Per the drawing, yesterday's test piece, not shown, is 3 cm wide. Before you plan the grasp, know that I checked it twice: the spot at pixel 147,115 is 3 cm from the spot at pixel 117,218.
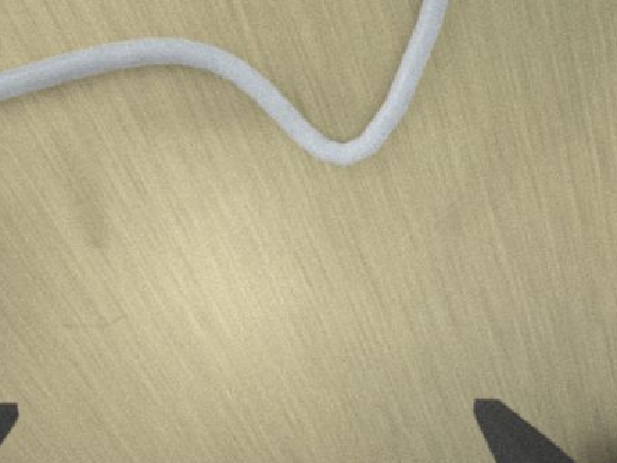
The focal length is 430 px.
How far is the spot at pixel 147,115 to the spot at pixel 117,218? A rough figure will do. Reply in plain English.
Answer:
You said it's 3 cm.
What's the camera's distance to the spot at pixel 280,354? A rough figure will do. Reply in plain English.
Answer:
Depth: 14 cm.
